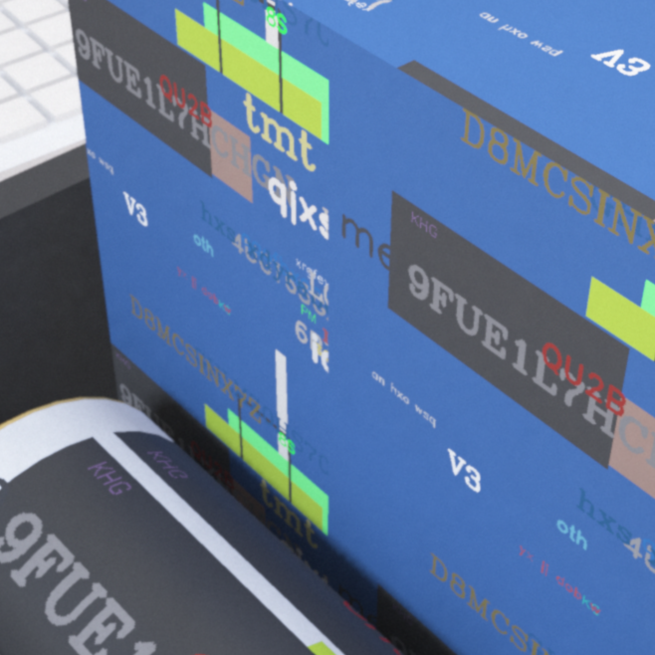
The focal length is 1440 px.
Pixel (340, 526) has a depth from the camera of 28 cm.
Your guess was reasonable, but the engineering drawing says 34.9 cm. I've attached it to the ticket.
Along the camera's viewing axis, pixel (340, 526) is 34.9 cm out.
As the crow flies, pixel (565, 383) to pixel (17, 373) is 21.9 cm.
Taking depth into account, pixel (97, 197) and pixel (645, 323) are 18.5 cm apart.
